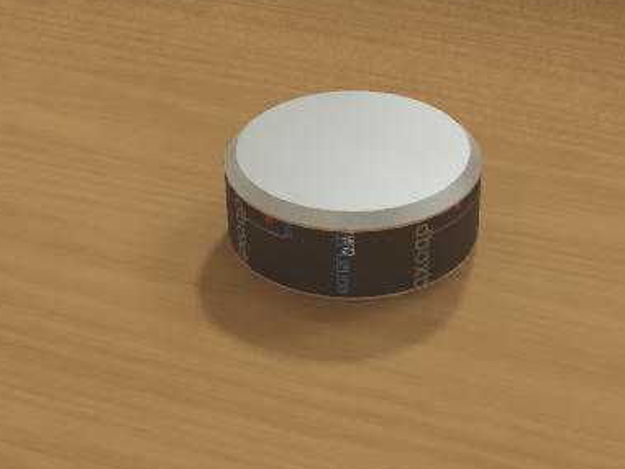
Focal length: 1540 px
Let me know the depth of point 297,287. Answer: 49.2 cm
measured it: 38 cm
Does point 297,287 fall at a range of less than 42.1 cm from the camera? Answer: yes
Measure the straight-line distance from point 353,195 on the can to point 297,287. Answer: 2.7 cm
